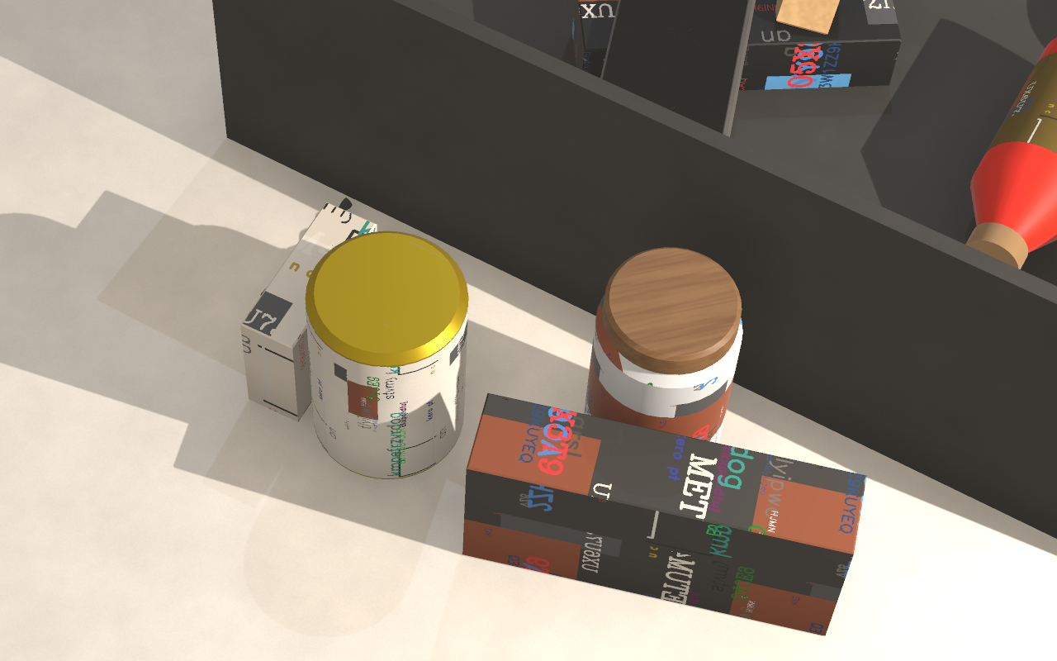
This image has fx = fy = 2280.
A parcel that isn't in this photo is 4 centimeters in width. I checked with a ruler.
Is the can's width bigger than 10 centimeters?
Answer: nope
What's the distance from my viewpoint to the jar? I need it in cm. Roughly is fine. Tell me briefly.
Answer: Around 99 centimeters.
